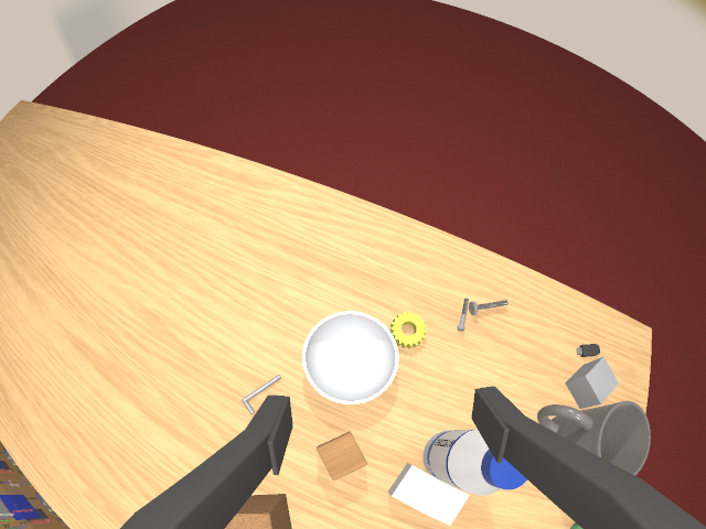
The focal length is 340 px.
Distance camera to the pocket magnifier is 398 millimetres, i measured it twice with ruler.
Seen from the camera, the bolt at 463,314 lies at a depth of 326 millimetres.
